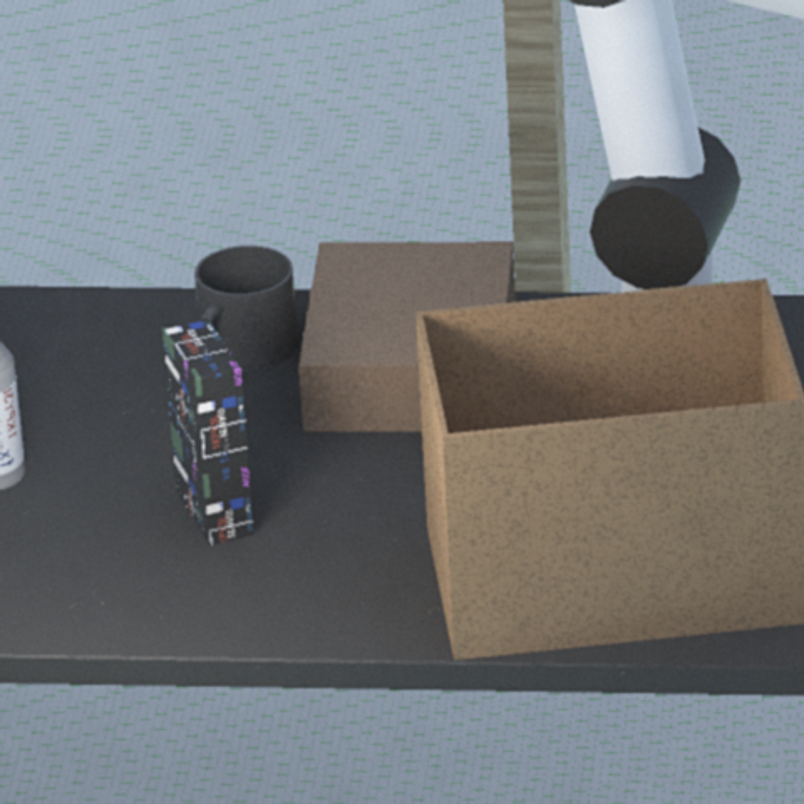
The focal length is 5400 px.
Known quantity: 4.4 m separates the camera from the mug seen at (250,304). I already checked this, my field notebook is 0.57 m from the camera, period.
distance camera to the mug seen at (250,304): 4.4 m
